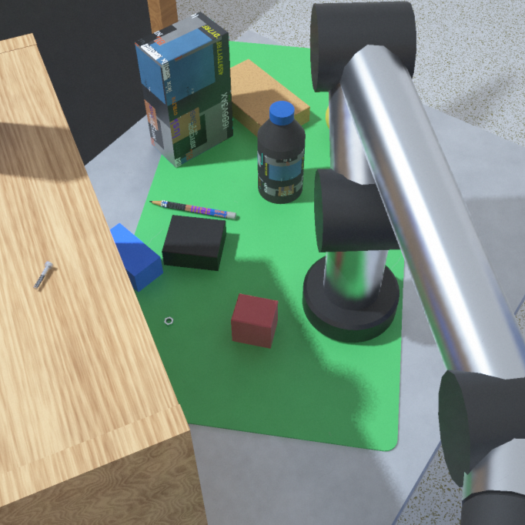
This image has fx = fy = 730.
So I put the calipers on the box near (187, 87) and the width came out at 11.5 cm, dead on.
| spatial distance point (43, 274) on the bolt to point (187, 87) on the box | 49.9 cm |
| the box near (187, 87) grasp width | 11.5 cm |
